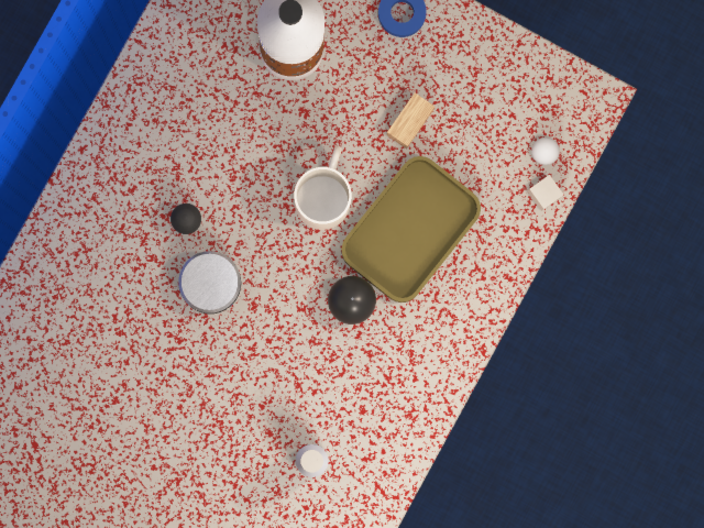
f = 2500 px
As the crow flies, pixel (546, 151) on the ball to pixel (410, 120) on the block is 0.2 metres.
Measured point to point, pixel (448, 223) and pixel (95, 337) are 0.5 metres apart.
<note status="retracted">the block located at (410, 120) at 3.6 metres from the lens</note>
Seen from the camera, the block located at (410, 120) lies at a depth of 3.4 metres.
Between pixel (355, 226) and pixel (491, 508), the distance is 1 metre.
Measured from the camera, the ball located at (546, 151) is 3.4 metres away.
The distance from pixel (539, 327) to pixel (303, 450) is 1 metre.
